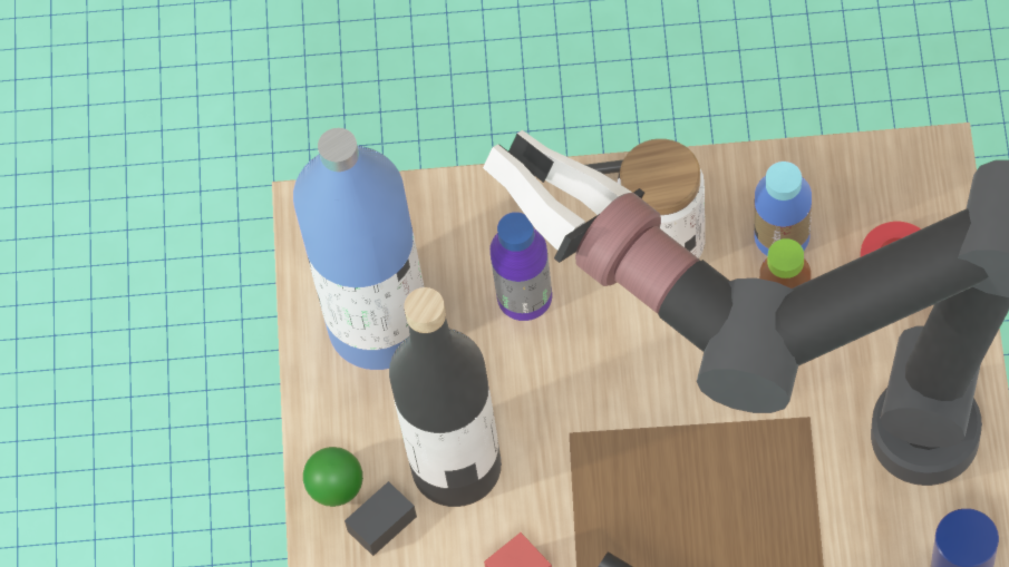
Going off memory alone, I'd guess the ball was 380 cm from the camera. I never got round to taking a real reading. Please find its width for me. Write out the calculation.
Depth: about 261.2 cm
Endpoints: (311, 497), (353, 455)
Size in the image = sqrt((353 - 311)^2 + (497 - 455)^2) = 59 px
Focal length: about 3170 px
Real size = depth * size in the image / focal length = 261.2 * 59 / 3170 = 4.9 cm
